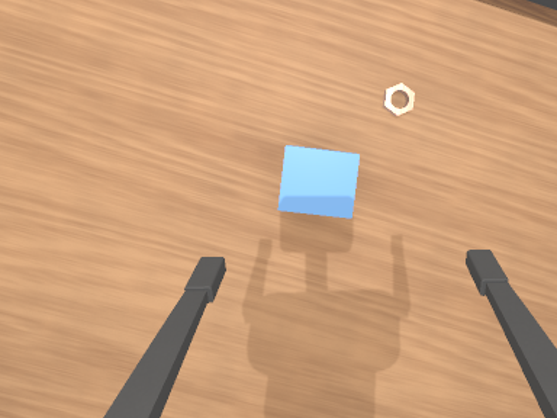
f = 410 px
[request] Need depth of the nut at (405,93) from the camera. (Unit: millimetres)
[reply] 352 mm
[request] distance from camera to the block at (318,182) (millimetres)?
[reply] 350 mm
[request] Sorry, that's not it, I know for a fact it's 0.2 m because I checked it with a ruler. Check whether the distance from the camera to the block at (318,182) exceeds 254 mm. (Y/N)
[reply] N
